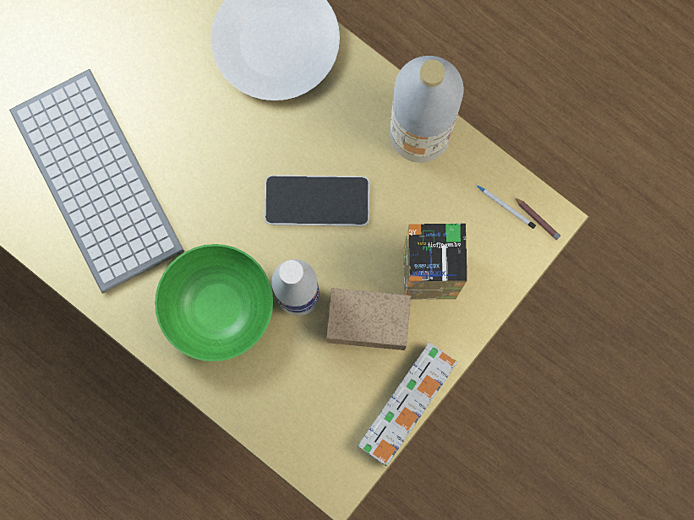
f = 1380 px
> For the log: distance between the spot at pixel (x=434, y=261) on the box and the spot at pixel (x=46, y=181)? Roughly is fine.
2 feet
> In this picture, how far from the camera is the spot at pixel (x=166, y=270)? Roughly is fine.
6 feet
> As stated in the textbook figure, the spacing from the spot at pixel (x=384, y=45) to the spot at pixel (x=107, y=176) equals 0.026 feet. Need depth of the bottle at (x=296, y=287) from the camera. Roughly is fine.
6 feet
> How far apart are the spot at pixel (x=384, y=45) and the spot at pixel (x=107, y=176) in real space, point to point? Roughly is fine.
That 0.026 feet doesn't fit this picture. I'd estimate 3 feet.
